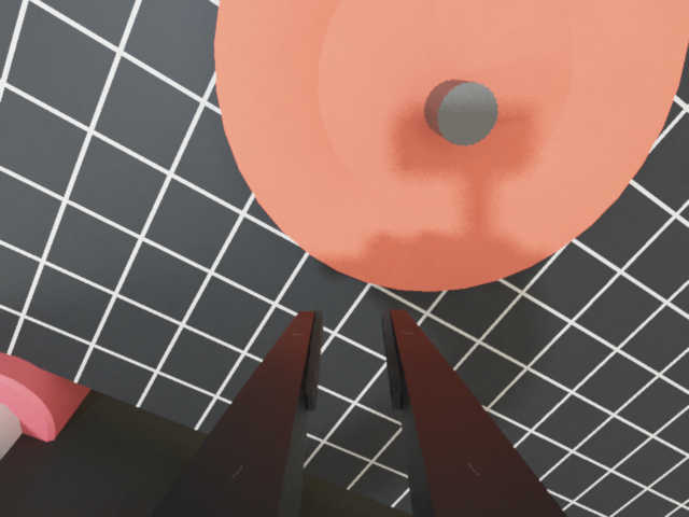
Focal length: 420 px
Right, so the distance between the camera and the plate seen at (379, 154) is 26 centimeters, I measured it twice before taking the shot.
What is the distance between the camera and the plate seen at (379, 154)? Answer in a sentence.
It's 26 centimeters.

